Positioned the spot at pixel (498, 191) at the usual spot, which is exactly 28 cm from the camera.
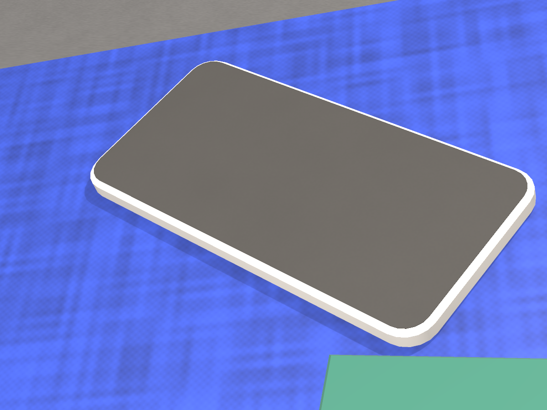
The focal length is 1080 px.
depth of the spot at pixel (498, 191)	28 cm
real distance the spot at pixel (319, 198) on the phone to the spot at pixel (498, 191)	4.8 cm
